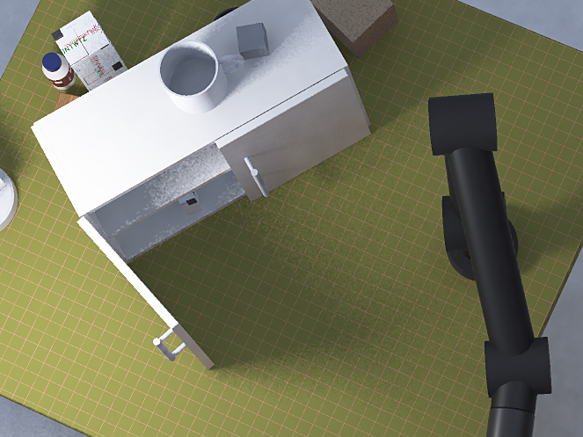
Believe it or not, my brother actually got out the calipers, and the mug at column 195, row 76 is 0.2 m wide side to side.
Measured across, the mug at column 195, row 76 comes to 0.2 m.
